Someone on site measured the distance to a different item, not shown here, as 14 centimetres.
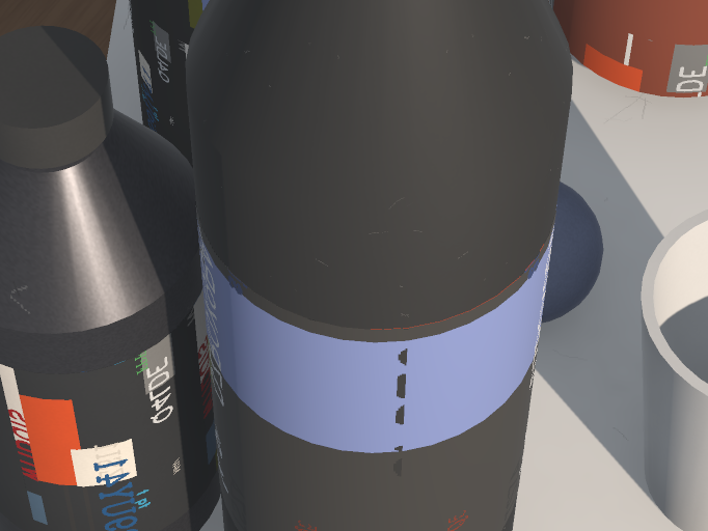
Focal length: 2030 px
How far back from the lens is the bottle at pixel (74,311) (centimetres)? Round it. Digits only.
45
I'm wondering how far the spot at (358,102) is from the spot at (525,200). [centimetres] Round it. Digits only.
5
